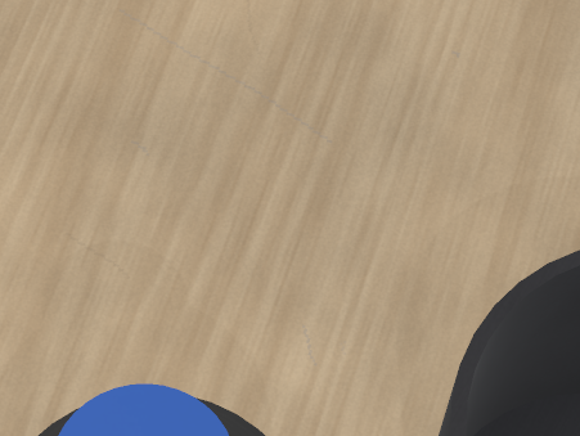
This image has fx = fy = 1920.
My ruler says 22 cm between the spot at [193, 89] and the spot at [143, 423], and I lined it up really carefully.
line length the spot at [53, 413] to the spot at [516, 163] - 15.1 cm
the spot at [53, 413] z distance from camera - 51.6 cm
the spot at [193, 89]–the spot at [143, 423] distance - 22 cm
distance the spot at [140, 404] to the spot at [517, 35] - 25.3 cm
